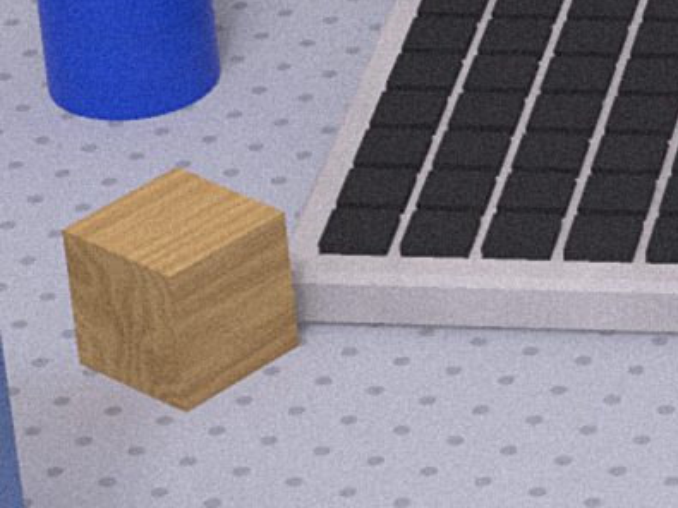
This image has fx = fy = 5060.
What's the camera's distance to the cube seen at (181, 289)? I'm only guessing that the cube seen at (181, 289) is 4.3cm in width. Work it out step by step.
Real span: about 4.9 cm
Endpoints: (73, 303), (291, 275)
Span in the image = sqrt((291 - 73)^2 + (303 - 275)^2) = 220 px
Distance = focal length * real span / span in the image = 5060 * 4.9 / 220 = 112.7 cm
